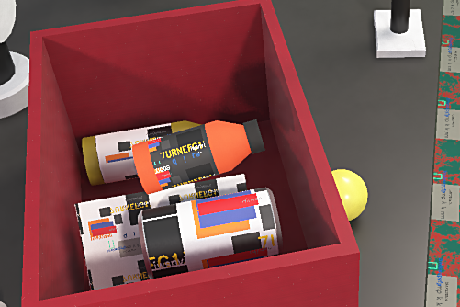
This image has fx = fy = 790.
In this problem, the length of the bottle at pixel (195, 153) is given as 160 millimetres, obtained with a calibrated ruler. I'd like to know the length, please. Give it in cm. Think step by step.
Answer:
True span = 16.0 cm (as stated)
No estimate is needed, so the answer is 16.0 cm.
